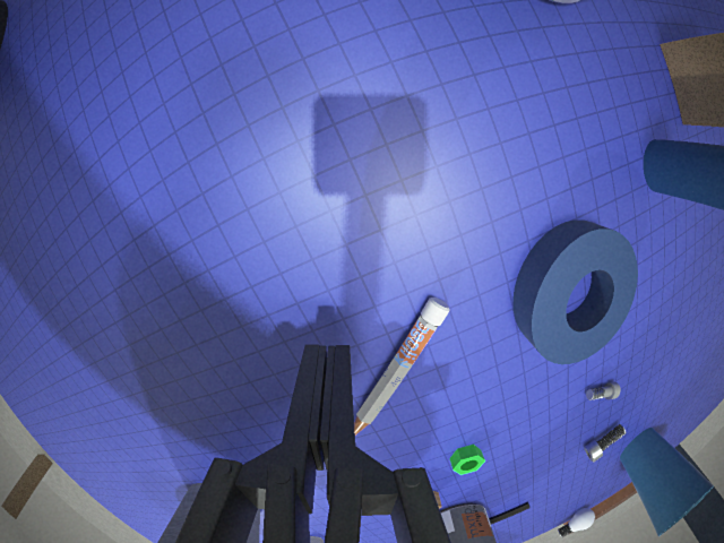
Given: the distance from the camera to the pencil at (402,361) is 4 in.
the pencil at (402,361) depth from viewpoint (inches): 4
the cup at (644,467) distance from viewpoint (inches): 5
